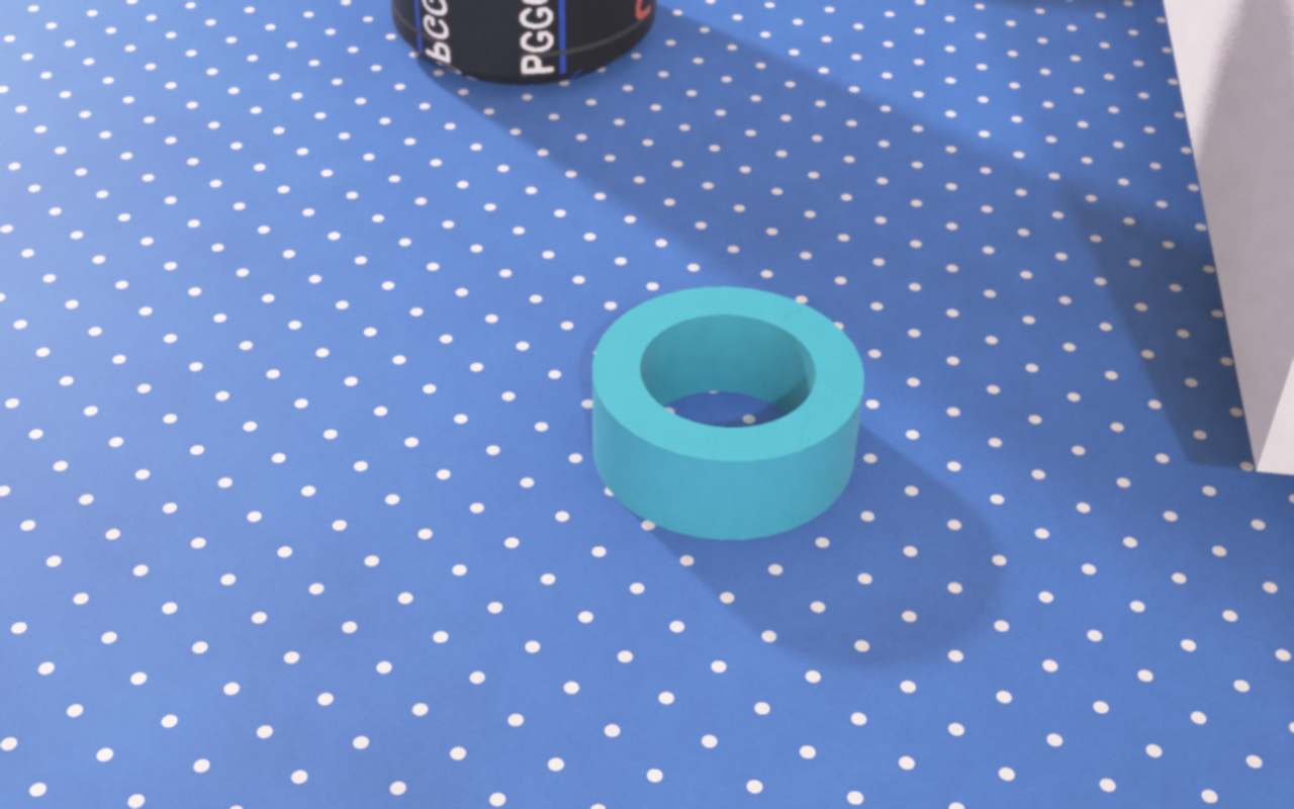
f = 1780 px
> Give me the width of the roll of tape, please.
The roll of tape: about 4.7 cm.
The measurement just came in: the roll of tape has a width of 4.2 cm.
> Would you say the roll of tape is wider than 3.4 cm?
yes
